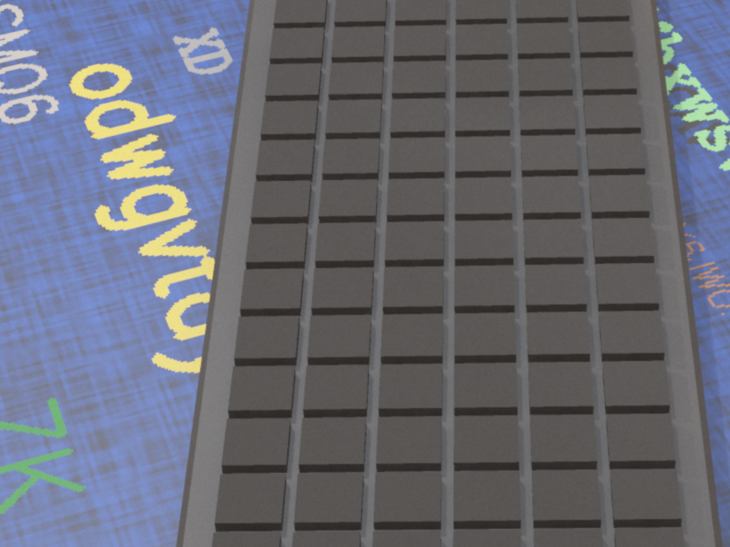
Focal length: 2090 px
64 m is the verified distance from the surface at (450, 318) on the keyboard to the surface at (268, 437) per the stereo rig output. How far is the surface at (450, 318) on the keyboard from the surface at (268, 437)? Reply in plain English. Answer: 64 m can't be right. It looks like about 64 millimetres.
